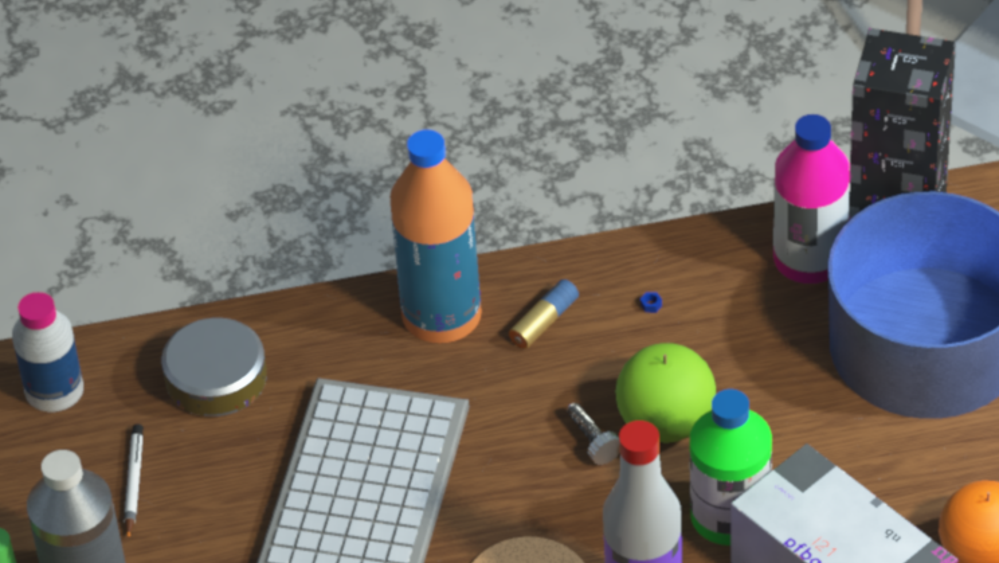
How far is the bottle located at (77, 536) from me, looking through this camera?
3.06 metres
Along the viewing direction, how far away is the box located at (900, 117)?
3.23 metres
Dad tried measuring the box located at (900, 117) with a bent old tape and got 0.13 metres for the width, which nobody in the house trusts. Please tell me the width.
0.08 metres
